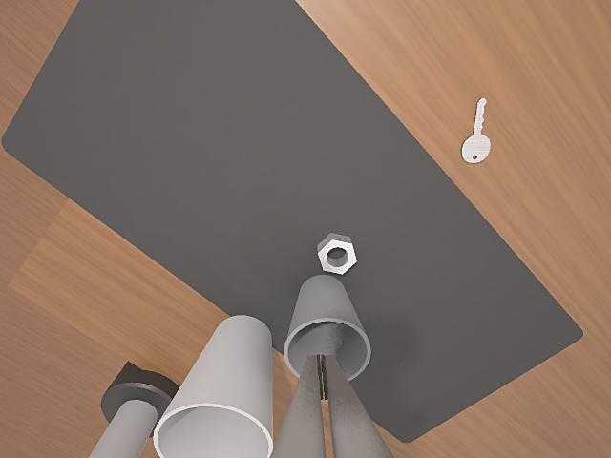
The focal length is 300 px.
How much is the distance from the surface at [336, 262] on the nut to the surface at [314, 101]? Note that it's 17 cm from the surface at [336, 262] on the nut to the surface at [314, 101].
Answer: 17 cm
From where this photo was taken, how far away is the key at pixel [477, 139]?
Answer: approx. 29.5 cm
